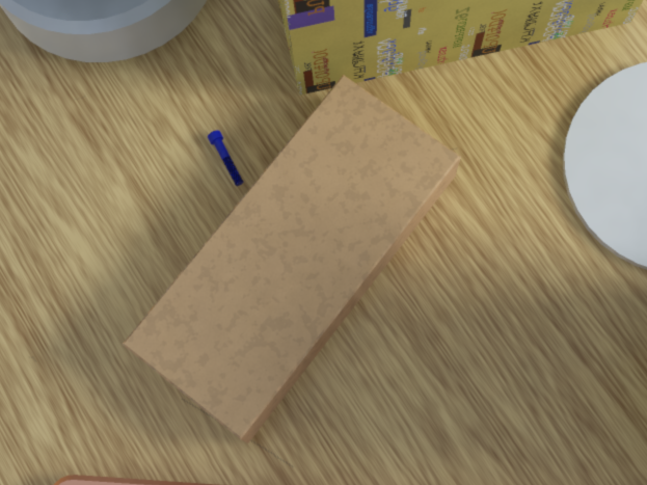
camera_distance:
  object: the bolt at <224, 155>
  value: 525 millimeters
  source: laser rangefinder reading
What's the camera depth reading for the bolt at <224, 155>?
525 millimeters
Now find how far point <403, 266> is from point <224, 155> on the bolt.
approx. 113 millimeters
